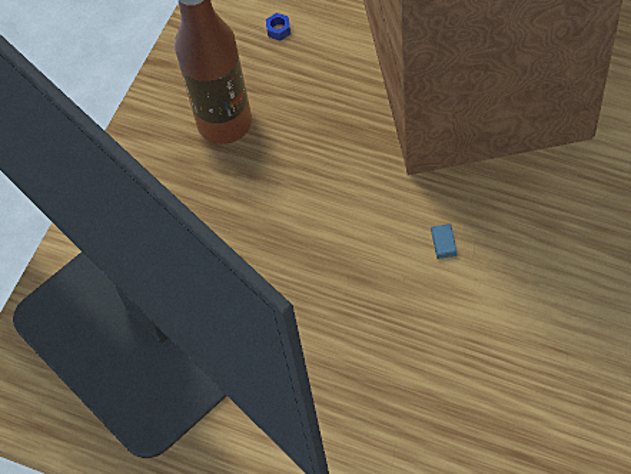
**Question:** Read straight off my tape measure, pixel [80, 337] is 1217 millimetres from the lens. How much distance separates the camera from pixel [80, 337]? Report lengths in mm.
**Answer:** 1217 millimetres

